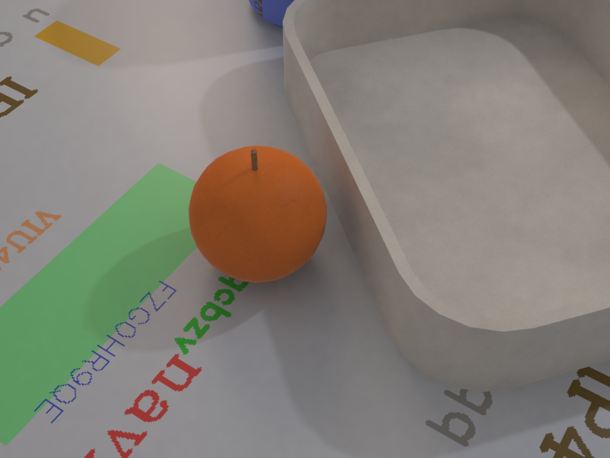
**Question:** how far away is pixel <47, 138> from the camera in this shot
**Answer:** 43.7 cm

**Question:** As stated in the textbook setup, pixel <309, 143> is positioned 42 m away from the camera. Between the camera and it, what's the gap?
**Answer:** Roughly 42.4 cm. The 42 m figure must have the wrong number or unit.

